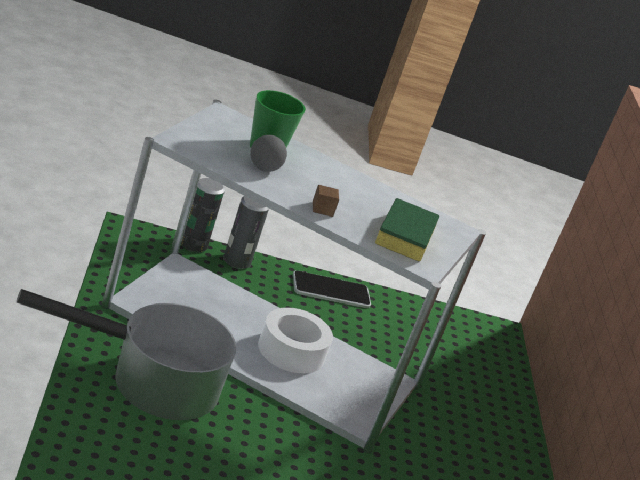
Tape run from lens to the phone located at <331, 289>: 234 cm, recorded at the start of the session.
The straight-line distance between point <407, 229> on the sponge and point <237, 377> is 39 cm.
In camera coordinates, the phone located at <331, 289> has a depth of 234 cm.
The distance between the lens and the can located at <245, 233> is 228 cm.
